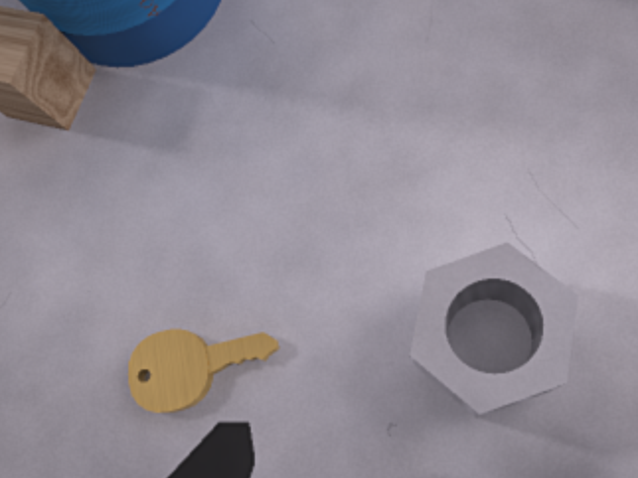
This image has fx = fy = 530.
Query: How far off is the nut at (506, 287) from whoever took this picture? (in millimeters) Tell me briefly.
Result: Close to 131 millimeters.
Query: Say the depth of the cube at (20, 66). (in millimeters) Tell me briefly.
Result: The camera is 185 millimeters from the cube at (20, 66).
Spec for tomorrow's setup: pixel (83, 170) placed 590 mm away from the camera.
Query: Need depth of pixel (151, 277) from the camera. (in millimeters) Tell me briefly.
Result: Looks like 176 millimeters.
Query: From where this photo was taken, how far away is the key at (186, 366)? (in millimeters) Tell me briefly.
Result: The key at (186, 366) sits about 157 millimeters away.
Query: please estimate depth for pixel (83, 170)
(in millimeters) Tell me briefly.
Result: Estimated at 197 millimeters.
